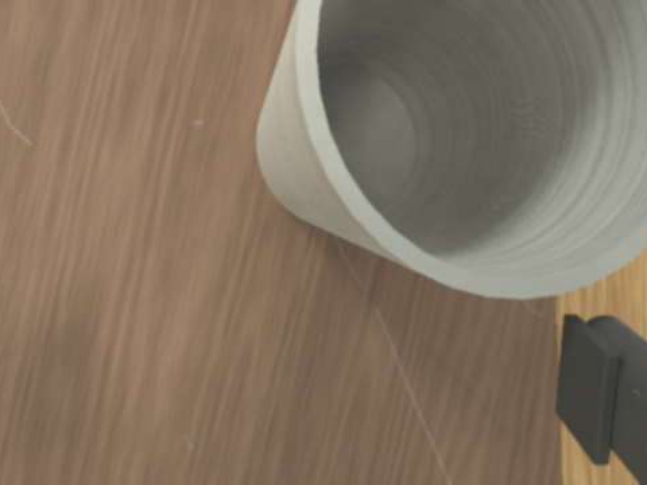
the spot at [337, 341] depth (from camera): 7.9 inches
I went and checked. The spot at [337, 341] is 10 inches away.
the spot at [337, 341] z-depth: 10 inches
